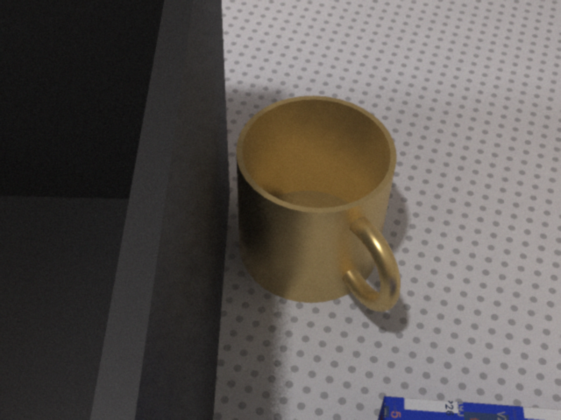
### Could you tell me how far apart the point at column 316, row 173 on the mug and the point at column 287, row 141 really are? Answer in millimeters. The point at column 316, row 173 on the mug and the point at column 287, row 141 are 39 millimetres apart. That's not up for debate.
39 millimetres

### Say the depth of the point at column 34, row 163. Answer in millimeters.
507 millimetres

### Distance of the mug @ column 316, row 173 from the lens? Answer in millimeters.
526 millimetres

